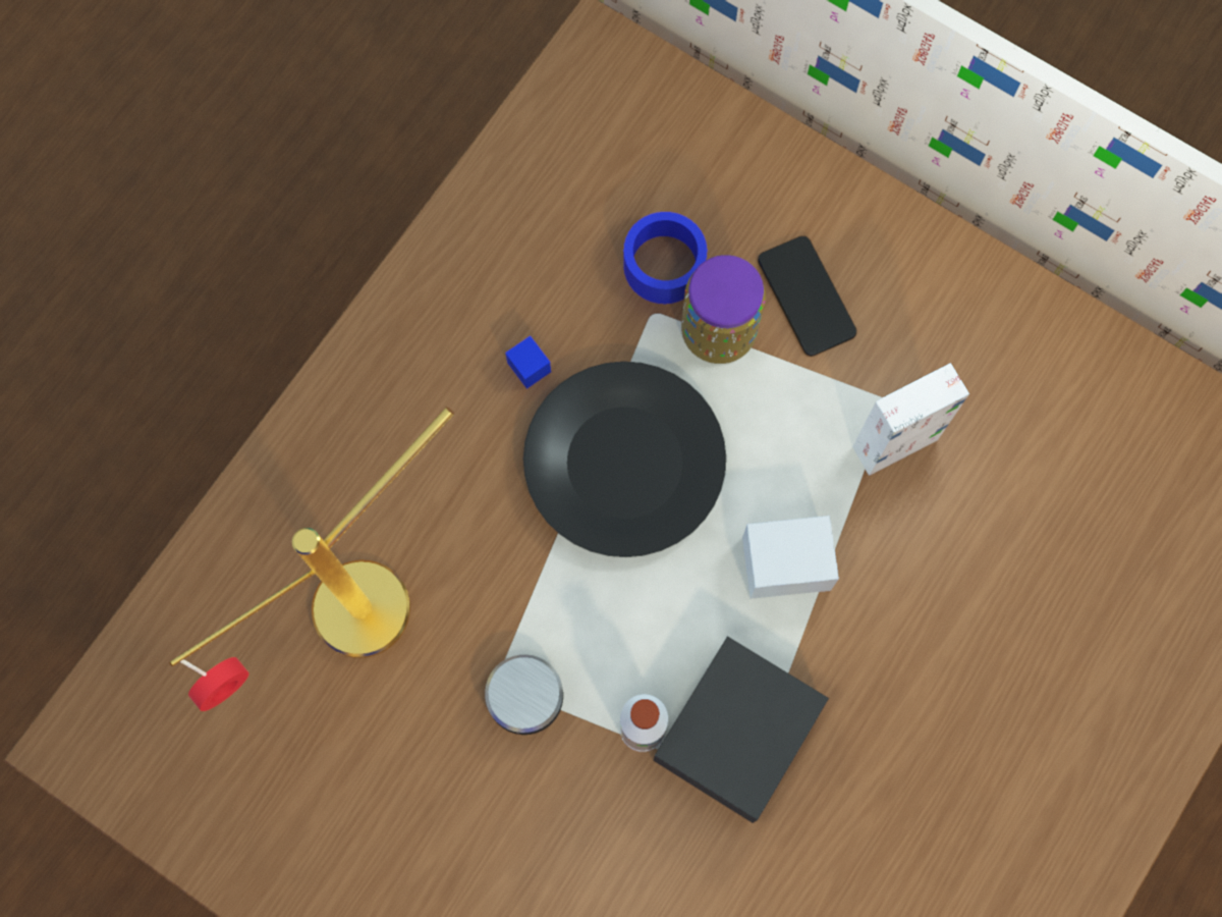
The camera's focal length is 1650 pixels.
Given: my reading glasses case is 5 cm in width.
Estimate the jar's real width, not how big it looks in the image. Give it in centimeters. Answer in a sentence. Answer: I'd put it at 9 cm.
